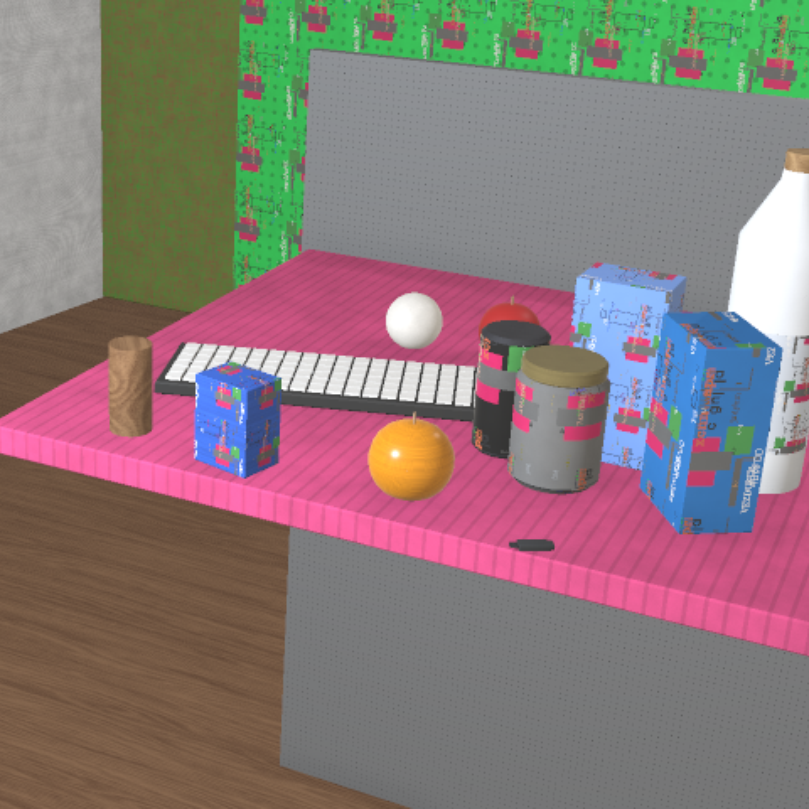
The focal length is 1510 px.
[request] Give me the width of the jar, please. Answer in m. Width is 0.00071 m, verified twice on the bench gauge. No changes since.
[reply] About 0.08 m, going by the photo. Is 0.00071 m a typo?
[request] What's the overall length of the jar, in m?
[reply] about 0.14 m
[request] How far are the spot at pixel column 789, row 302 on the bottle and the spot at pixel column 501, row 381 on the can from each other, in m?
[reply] about 0.27 m
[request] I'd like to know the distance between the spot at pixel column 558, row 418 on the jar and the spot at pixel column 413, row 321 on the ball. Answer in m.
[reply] about 0.38 m
